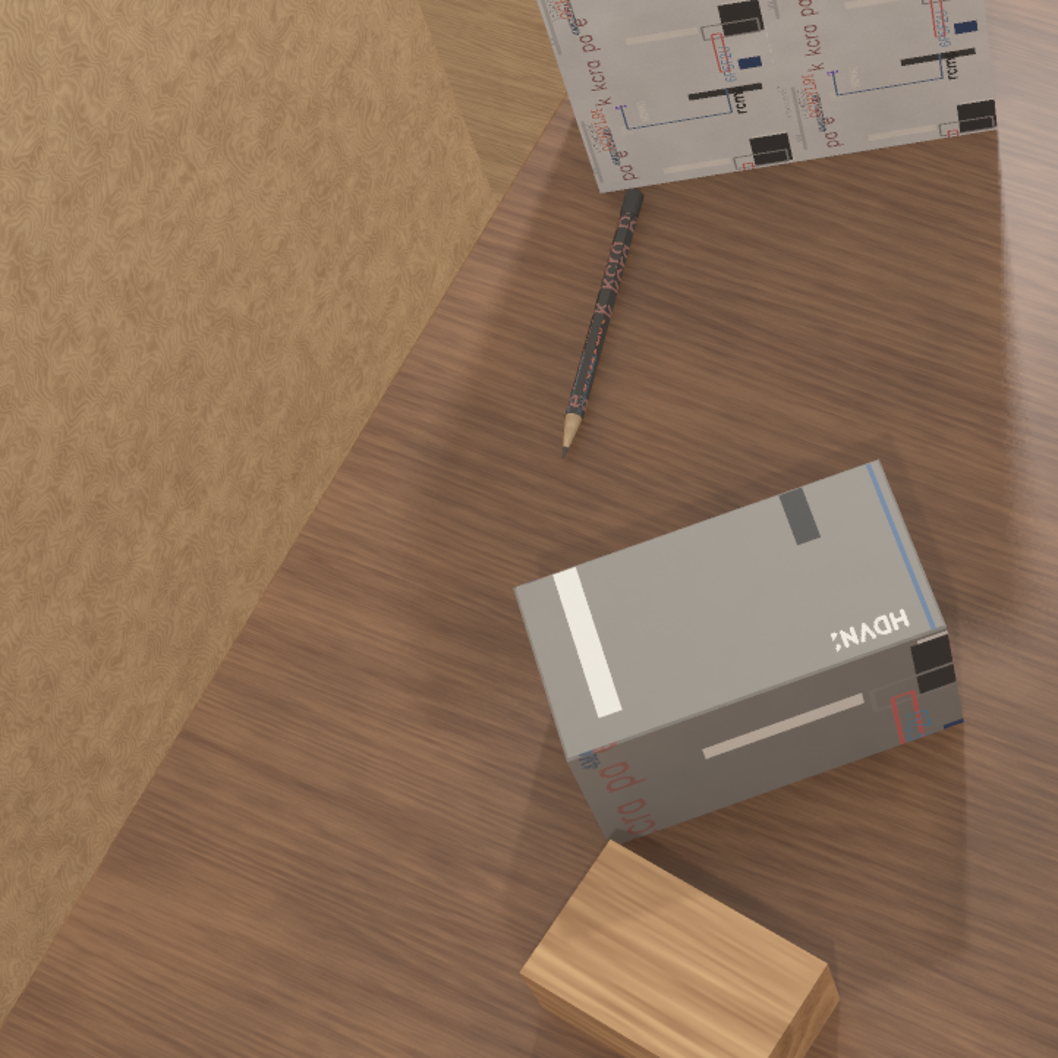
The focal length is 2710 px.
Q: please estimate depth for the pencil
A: 40.3 inches
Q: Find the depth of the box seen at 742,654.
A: 34.2 inches
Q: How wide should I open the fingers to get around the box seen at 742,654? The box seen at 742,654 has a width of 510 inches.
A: About 5 inches, going by the photo. Is 510 inches a typo?
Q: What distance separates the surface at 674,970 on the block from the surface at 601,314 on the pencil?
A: 10.8 inches
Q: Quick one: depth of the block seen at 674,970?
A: 34 inches
